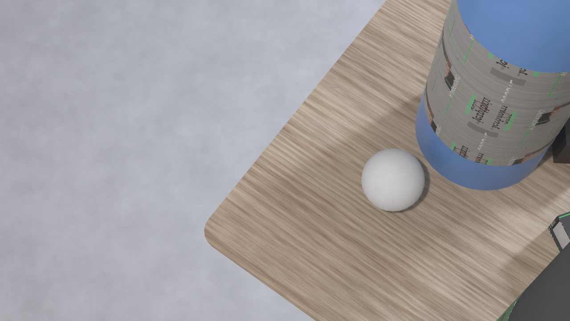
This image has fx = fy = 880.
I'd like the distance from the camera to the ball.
53.6cm
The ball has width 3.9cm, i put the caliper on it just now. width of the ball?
3.9cm
